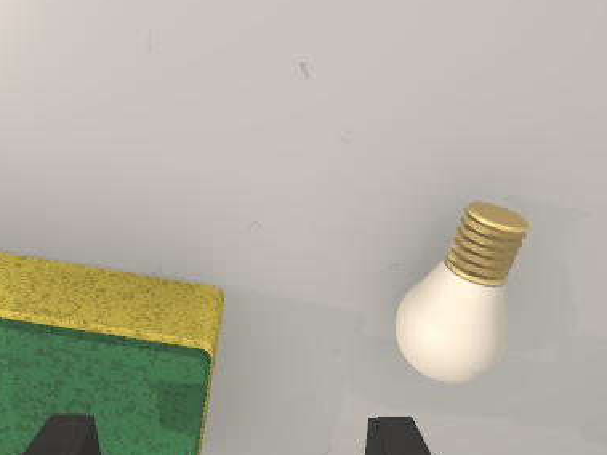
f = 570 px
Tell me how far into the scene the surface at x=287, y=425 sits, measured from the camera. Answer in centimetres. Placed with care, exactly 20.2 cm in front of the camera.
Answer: 20.2 cm.
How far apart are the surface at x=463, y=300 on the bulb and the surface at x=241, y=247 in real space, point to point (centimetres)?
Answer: 6.6 cm.
